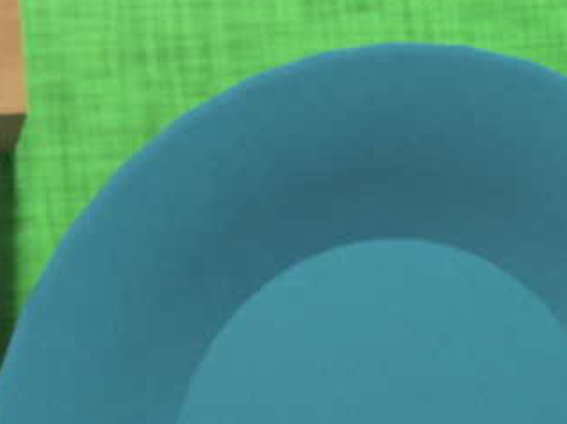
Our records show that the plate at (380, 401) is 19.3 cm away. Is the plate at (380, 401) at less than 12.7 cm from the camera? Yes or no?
No.

